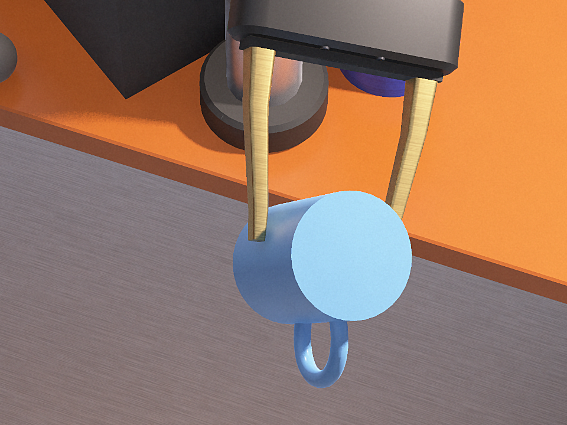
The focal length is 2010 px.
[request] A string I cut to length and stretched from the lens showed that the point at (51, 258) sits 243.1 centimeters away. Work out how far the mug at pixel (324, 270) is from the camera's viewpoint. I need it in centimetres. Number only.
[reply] 107.6
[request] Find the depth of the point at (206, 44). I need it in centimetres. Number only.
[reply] 162.2
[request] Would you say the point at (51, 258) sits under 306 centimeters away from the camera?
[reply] Yep
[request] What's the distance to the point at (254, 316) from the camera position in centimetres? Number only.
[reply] 239.1
